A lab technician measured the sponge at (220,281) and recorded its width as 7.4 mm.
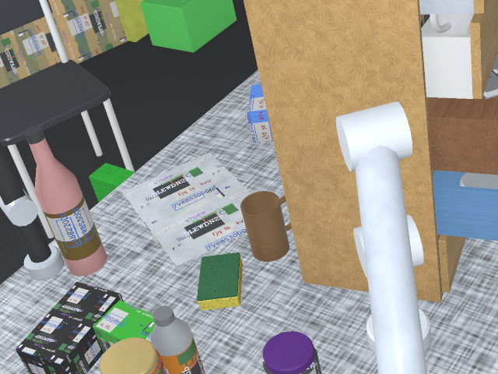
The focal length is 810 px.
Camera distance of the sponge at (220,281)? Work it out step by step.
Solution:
7.4 mm can't be right, so I'll go by the picture.
True size ≈ 7.4 cm
Edges: (198, 281), (241, 281)
Size in pixels = 241 - 198 = 43 px
Depth = focal length × true size / size in pixels = 810 × 7.4 / 43 = 139.4 cm
